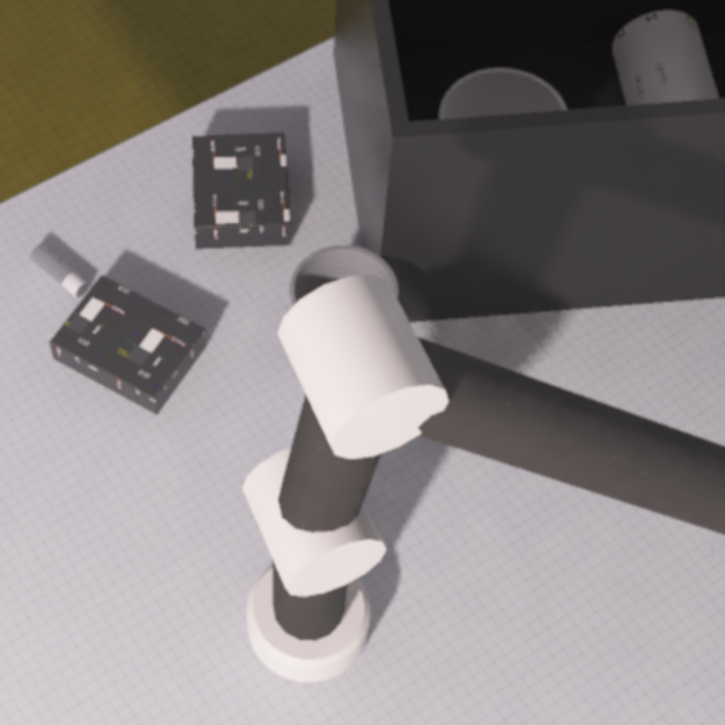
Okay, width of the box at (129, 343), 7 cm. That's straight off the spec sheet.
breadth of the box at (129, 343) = 7 cm.
